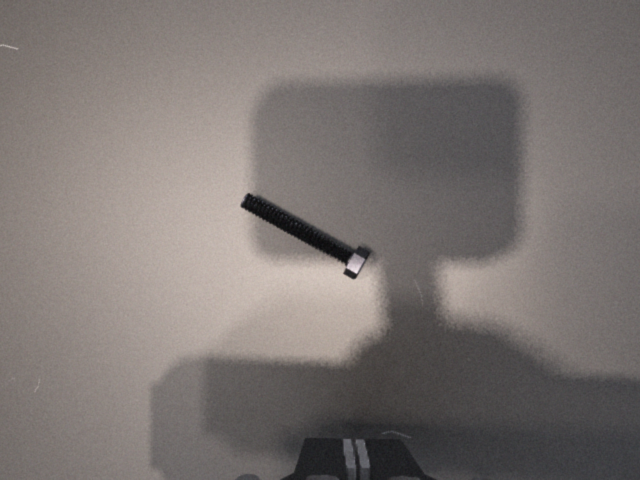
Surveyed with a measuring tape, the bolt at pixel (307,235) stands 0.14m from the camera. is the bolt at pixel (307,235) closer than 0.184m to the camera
Yes
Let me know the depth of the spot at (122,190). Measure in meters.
0.152m
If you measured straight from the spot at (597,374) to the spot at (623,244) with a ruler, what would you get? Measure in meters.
0.036m
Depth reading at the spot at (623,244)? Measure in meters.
0.137m
